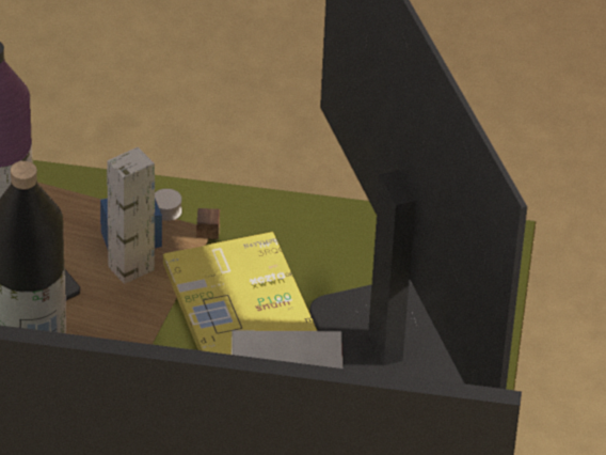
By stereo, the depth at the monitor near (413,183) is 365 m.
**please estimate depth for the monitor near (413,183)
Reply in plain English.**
365 m can't be right. It looks like about 365 cm.

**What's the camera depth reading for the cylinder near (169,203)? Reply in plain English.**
It's 401 cm away.

